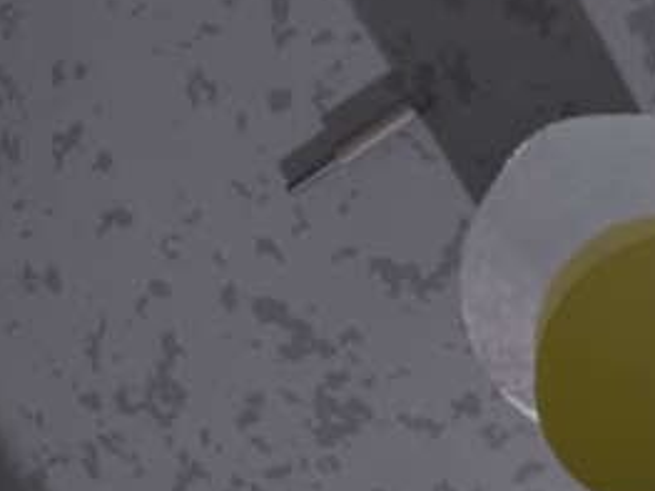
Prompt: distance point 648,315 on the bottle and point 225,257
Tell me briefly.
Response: Around 17.8 centimetres, point to point.

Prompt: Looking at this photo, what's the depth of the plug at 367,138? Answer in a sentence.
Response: The plug at 367,138 sits about 21 centimetres away.

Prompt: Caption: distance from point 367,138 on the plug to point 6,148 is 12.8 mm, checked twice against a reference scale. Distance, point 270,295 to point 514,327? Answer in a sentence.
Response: My estimate is 14.3 centimetres.

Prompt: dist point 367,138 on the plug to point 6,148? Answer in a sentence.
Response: 12.8 mm can't be right. It looks like about 12.8 centimetres.

